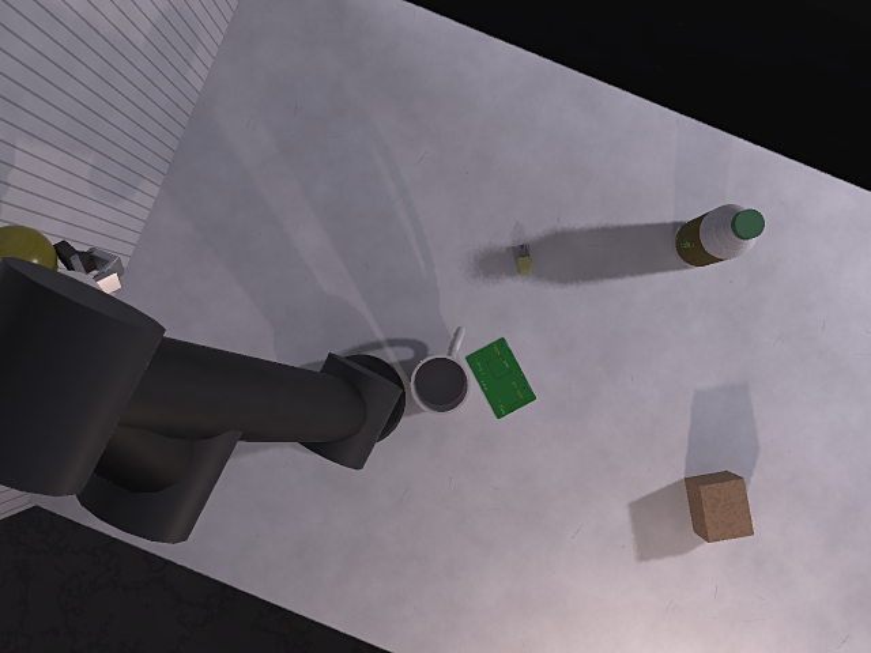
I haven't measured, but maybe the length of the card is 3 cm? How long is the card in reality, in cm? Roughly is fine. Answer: 9 cm.
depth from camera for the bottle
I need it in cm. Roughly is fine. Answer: 91 cm.
